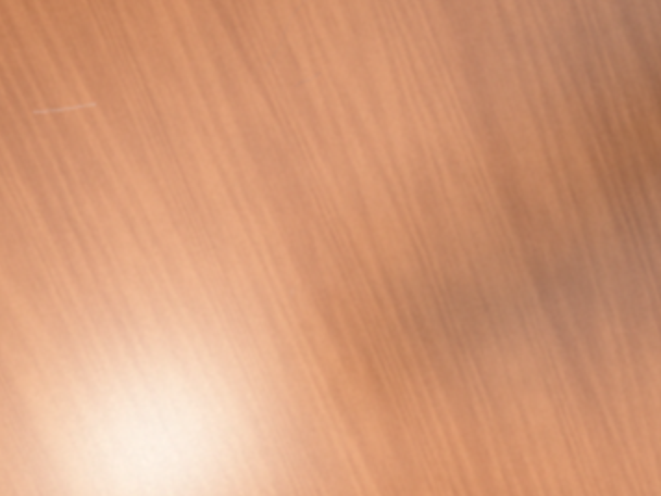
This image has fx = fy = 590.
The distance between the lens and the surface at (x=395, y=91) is 0.208 meters.
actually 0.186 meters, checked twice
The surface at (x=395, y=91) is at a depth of 0.186 meters.
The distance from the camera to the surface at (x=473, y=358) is 0.183 meters.
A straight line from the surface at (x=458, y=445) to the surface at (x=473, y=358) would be 0.029 meters long.
